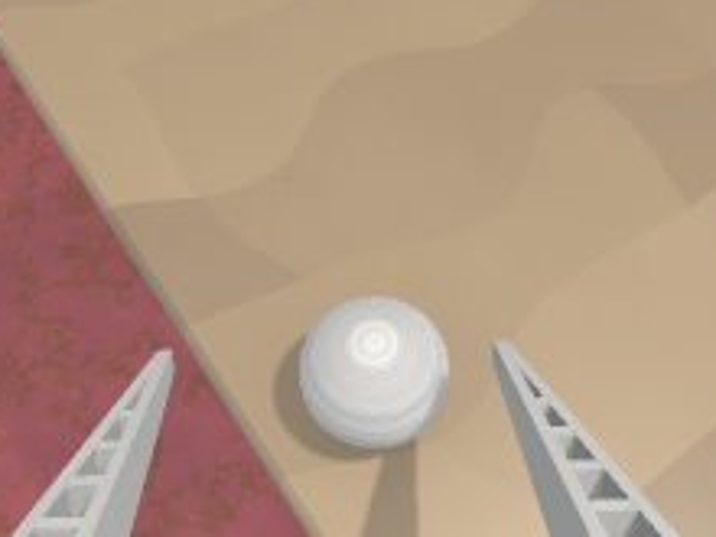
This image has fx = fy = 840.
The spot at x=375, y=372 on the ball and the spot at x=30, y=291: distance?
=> Roughly 95.8 cm in a straight line.
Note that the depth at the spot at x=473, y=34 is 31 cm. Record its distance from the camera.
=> Based on your figure, 31 cm.
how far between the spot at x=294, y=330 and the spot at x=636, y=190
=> I get 12.2 cm.
